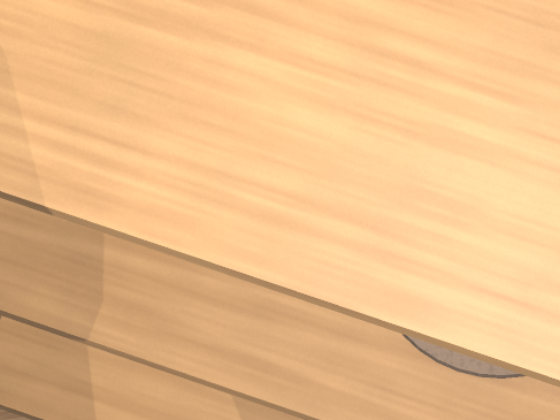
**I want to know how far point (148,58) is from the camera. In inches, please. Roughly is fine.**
Close to 40 inches.

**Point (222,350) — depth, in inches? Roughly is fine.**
Estimated at 45 inches.

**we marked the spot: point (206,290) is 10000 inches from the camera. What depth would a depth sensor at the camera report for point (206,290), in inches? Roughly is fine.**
About 45 inches, going by the photo. Is 10000 inches a typo?

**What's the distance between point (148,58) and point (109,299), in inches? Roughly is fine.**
Just about 6 inches.

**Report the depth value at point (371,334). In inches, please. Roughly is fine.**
Roughly 45 inches from the viewpoint.

